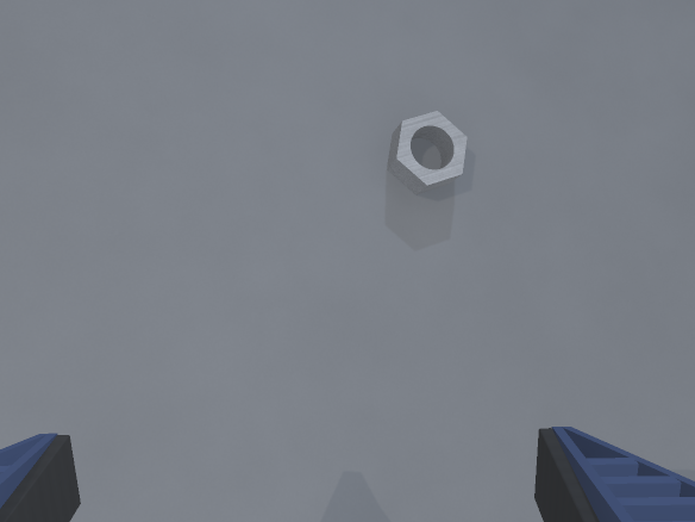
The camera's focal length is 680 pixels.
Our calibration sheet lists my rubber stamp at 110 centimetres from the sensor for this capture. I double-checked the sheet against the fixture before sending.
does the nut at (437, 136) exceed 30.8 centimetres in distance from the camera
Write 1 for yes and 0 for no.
0
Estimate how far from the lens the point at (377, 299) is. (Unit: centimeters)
24.9 centimetres
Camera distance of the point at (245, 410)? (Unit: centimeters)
23.2 centimetres
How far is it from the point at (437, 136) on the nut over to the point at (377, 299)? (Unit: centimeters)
6.6 centimetres
